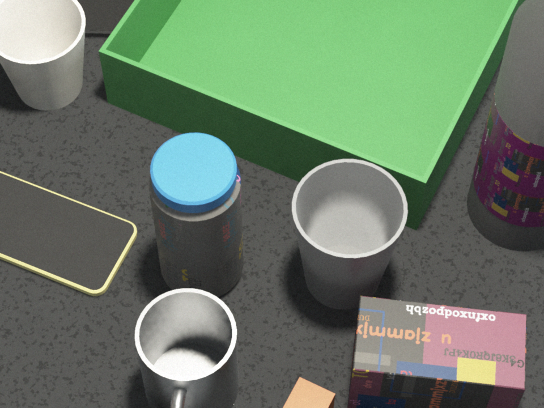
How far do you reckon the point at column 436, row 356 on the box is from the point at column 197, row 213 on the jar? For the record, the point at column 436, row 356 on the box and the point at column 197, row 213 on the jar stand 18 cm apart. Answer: 18 cm
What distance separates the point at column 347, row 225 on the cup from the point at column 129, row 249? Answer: roughly 16.1 cm
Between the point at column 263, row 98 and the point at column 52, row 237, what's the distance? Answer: roughly 20.2 cm
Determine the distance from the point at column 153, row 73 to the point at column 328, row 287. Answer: roughly 20.9 cm
